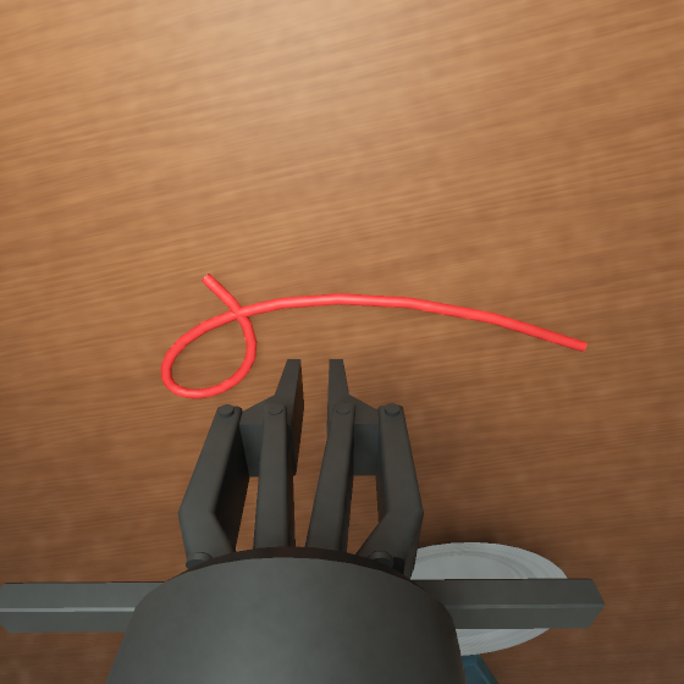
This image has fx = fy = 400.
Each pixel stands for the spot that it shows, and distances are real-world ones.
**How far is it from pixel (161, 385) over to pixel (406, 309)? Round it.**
Roughly 17 centimetres.

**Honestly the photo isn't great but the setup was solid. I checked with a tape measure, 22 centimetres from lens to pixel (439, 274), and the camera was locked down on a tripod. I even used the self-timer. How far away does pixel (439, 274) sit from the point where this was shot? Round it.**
The camera is 22 centimetres from pixel (439, 274).

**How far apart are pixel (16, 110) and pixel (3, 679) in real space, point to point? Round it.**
I get 73 centimetres.

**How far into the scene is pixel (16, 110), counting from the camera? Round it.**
It's 18 centimetres away.

